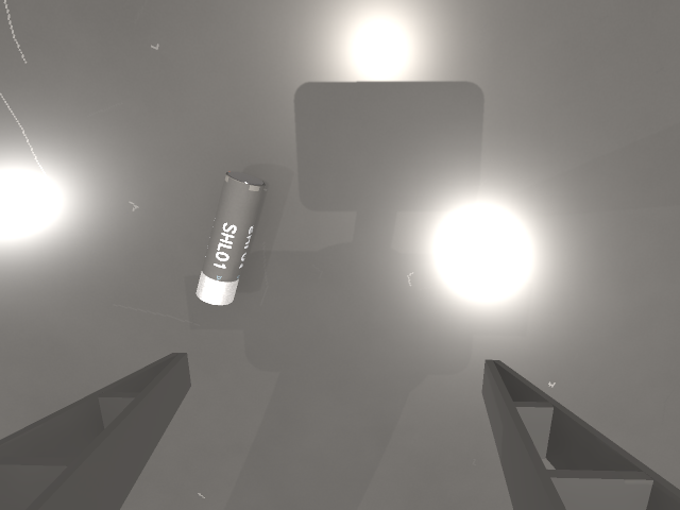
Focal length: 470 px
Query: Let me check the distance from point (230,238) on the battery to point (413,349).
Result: 0.089 m
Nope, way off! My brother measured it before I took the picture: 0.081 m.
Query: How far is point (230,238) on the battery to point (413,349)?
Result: 0.081 m
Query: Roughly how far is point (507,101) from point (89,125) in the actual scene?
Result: 0.141 m
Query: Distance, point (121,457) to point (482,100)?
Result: 0.139 m
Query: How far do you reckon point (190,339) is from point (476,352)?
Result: 0.112 m
